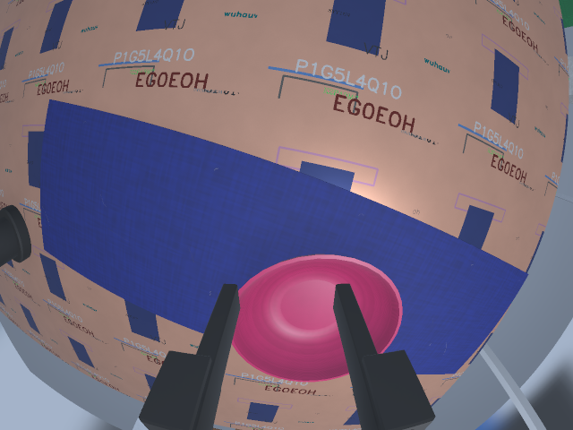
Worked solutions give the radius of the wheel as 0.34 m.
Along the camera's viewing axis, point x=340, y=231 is 0.21 m out.
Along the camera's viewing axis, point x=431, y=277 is 0.22 m out.
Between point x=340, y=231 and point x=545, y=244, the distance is 2.29 m.
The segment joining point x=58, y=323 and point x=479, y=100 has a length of 0.67 m.
